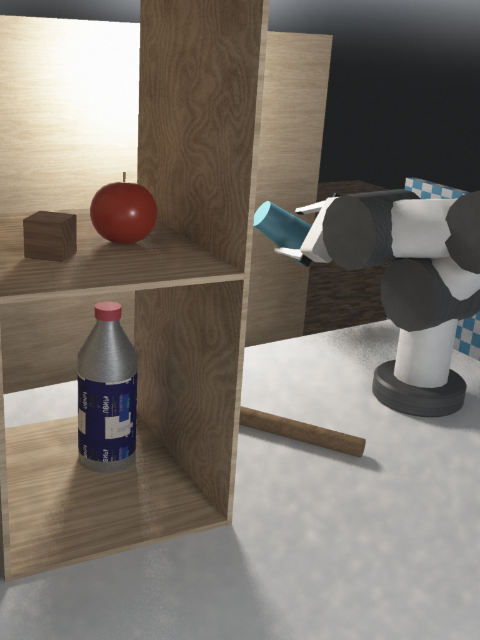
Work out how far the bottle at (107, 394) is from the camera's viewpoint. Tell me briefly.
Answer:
Estimated at 90.4 centimetres.
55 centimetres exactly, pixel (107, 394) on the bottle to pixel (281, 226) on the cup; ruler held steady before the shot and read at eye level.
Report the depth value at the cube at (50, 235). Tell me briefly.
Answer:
75.1 centimetres from the camera.
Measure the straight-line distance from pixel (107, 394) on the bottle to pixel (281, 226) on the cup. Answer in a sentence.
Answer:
The answer is 55 centimetres.
